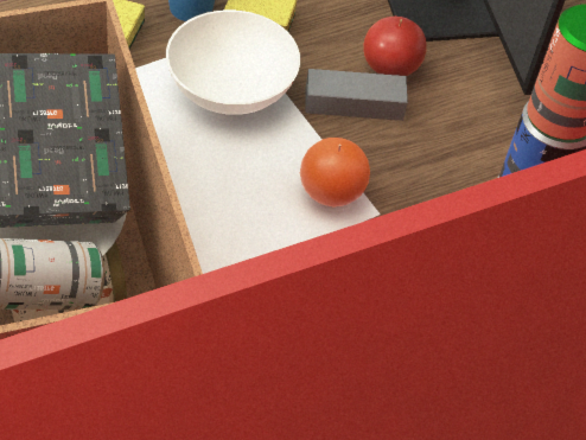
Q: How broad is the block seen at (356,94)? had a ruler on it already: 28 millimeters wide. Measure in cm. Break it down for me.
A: Actual span ≈ 2.8 cm (as stated)
There's nothing to calculate: the width is 2.8 cm.
